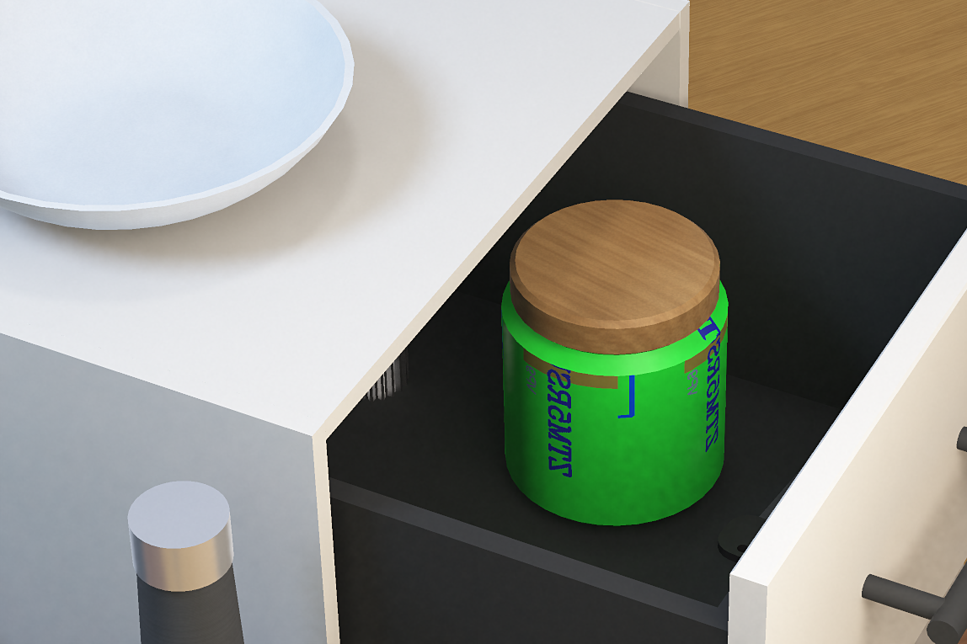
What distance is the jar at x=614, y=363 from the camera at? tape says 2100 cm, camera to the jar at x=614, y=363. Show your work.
2100 cm can't be right, so I'll go by the picture.
True size ≈ 11.5 cm
Edge pixels: (614, 199), (614, 526)
Size in pixels = 526 - 199 = 327 px
Focal length ≈ 3400 px
Distance = focal length · true size / size in pixels = 3400 · 11.5 / 327 = 119.6 cm
